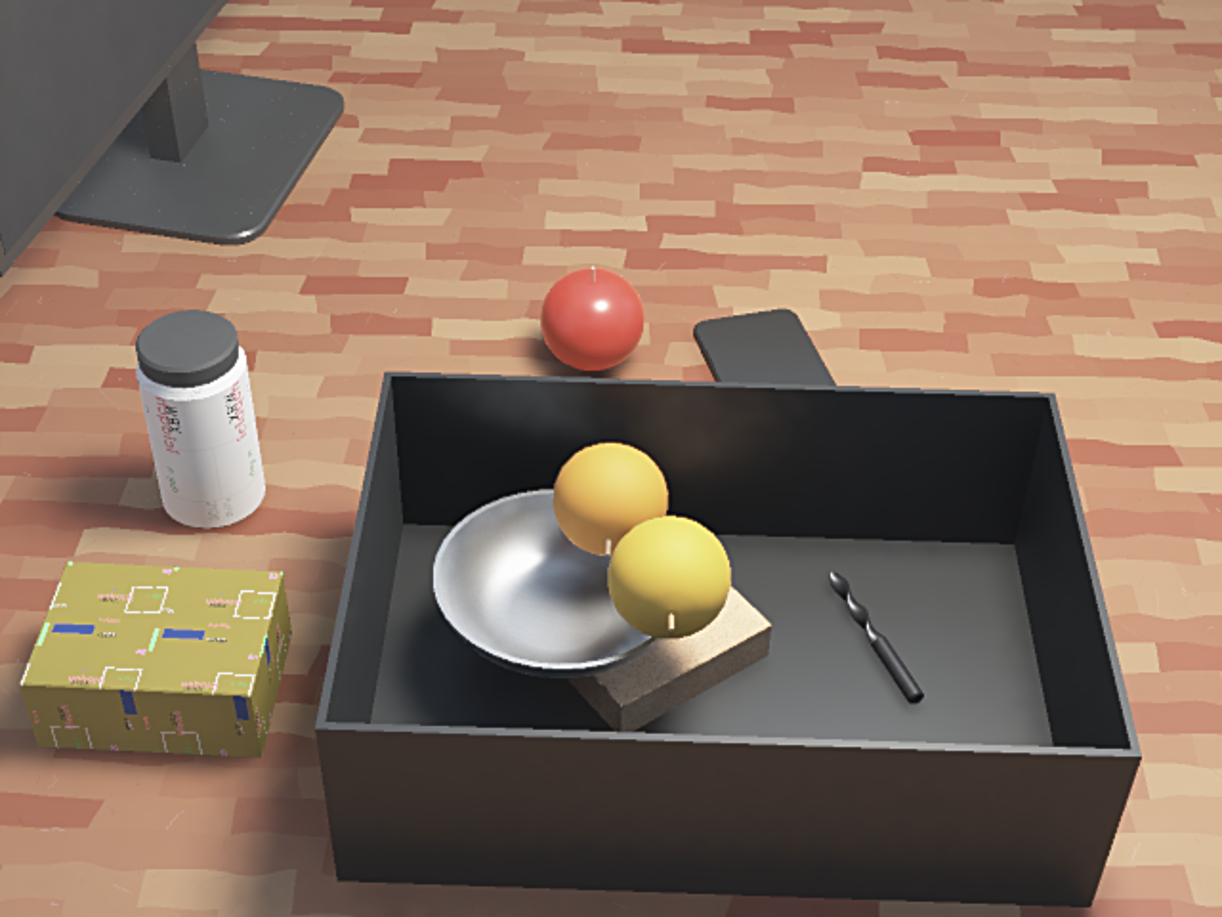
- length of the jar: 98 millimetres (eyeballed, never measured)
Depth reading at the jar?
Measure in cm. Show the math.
Real span ≈ 13.3 cm
Opposite edges: (180, 313), (222, 526)
Span in pixels = sqrt((222 - 180)^2 + (526 - 313)^2) = 217 px
Focal length ≈ 1800 px
Depth = focal length * real span / span in pixels = 1800 * 13.3 / 217 = 110.3 cm
